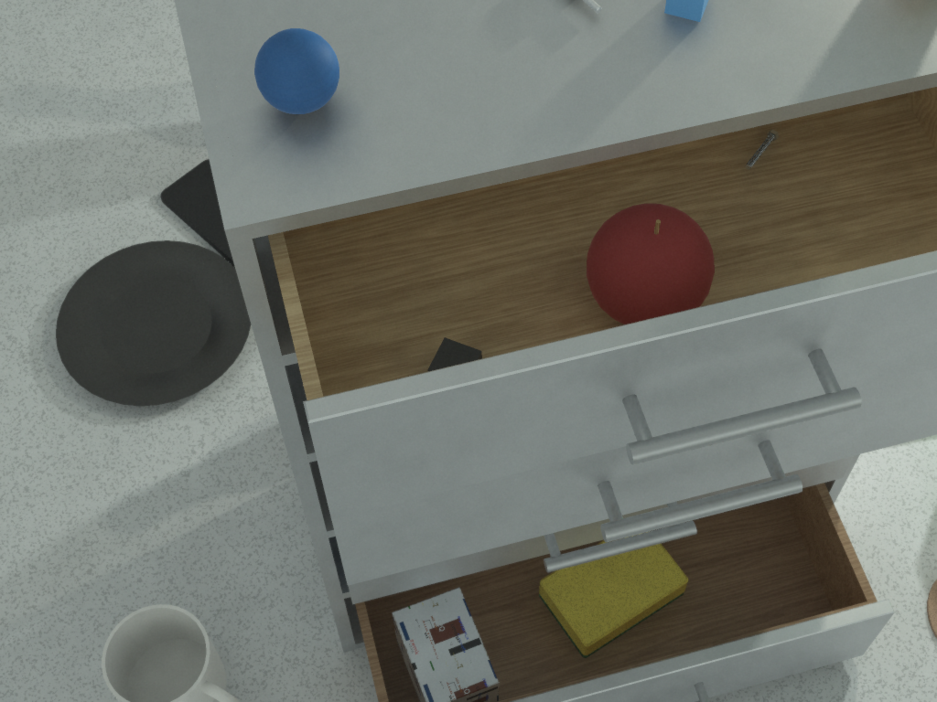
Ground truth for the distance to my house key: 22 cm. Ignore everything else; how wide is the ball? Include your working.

Depth ≈ 67.7 cm
Edge pixels: (254, 71), (339, 71)
Size in the image = 339 - 254 = 85 px
Focal length ≈ 1360 px
Real size = depth · size in the image / focal length = 67.7 · 85 / 1360 = 4.2 cm
